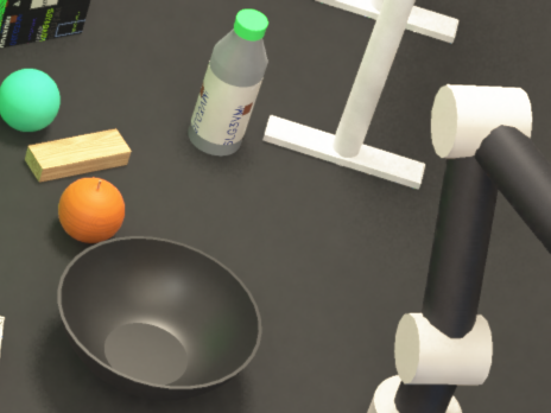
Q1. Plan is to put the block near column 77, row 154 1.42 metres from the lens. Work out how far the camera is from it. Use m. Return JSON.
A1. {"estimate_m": 3.01}

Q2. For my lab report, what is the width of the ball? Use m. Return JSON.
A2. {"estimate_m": 0.06}

